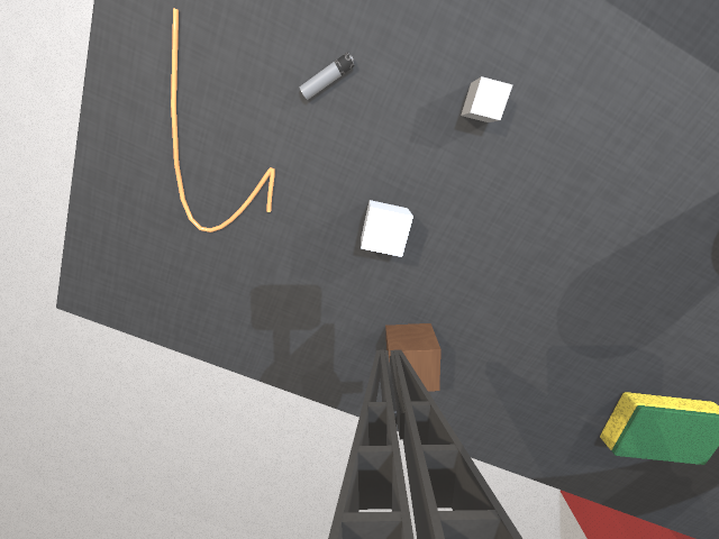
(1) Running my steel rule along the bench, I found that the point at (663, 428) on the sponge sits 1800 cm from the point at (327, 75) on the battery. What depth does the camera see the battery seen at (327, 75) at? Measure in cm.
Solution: 23.7 cm
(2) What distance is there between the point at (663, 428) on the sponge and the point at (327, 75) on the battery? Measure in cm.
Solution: That 1800 cm doesn't fit this picture. I'd estimate 47.9 cm.
